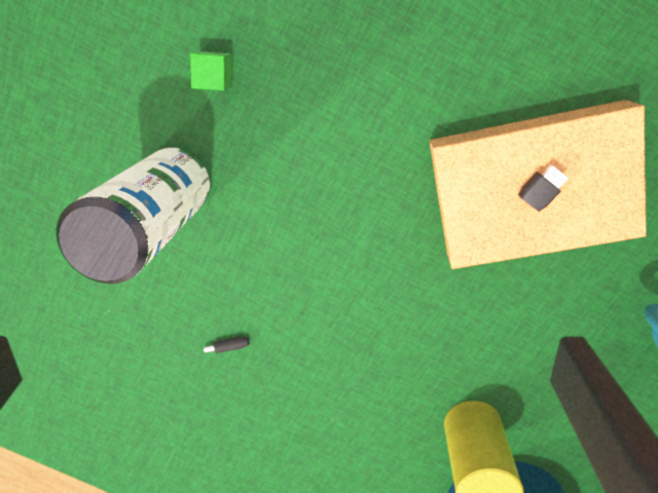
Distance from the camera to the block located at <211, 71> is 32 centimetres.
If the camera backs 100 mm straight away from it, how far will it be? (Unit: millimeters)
420 mm
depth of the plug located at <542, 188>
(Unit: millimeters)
Approximately 315 mm
